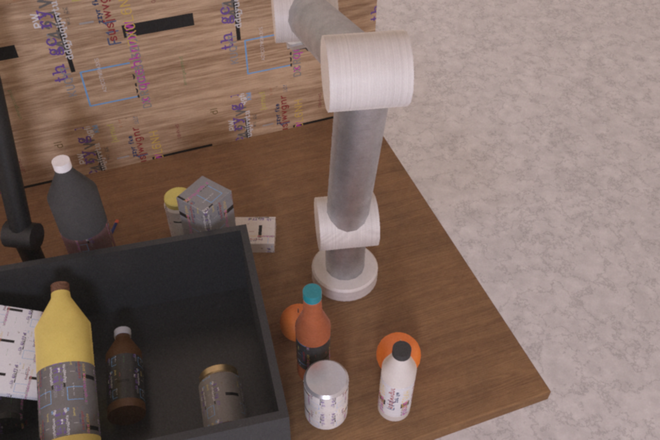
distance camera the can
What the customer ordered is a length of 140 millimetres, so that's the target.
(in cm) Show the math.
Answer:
True span ~ 12.3 cm
Opposite edges: (326, 359), (326, 429)
Apparent span = 429 - 359 = 70 px
Focal length ~ 710 px
Distance from the camera = focal length * true span / apparent span = 710 * 12.3 / 70 = 124.8 cm
